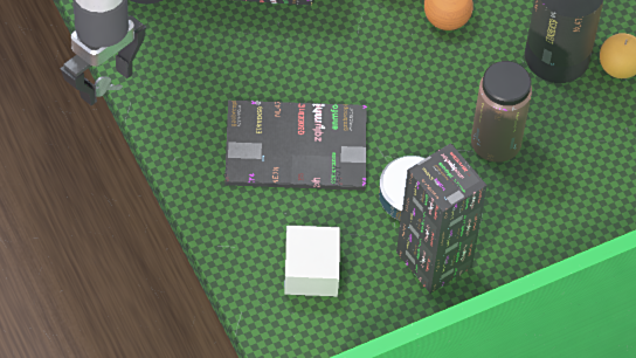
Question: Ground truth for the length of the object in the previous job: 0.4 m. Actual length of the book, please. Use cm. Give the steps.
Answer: Depth ≈ 339.5 cm
Endpoints: (227, 142), (365, 147)
Apparent size = sqrt((365 - 227)^2 + (147 - 142)^2) = 138 px
Focal length ≈ 2590 px
Actual size = depth * apparent size / focal length = 339.5 * 138 / 2590 = 18.1 cm
